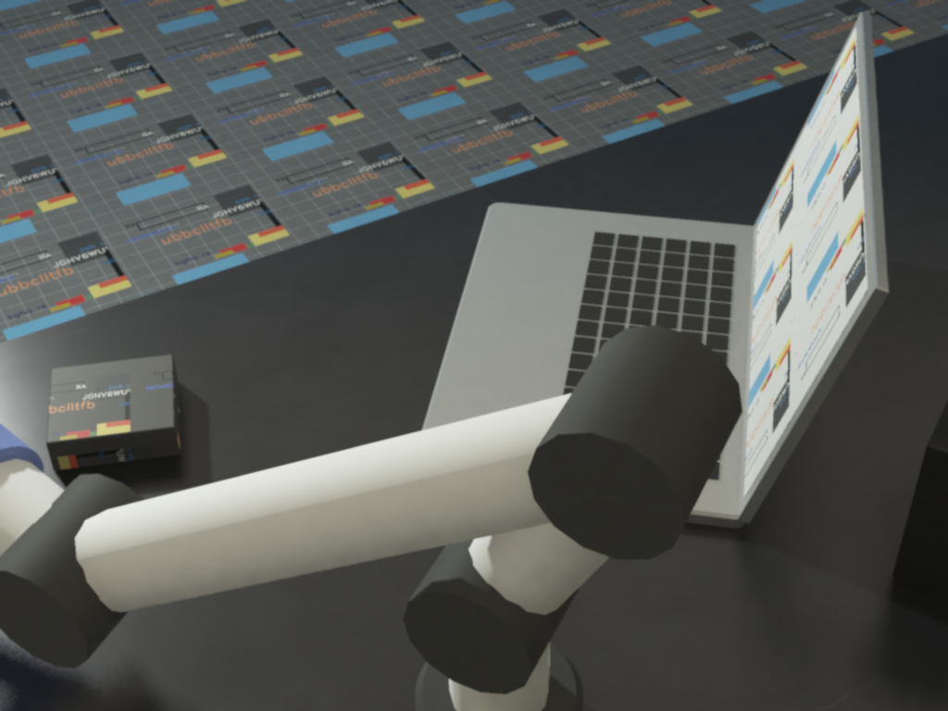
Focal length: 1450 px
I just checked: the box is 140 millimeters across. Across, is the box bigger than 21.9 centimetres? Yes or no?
no
